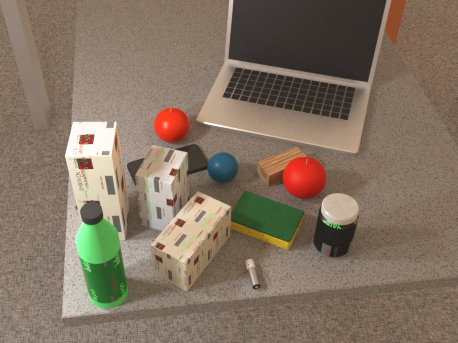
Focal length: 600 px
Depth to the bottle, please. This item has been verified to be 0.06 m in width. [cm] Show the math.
Real size ~ 6.0 cm (from the question)
Endpoints: (79, 259), (121, 251)
Size in pixels = sqrt((121 - 79)**2 + (259 - 251)**2) = 43 px
Distance from the camera = focal length * real size / size in pixels = 600 * 6.0 / 43 = 83.7 cm
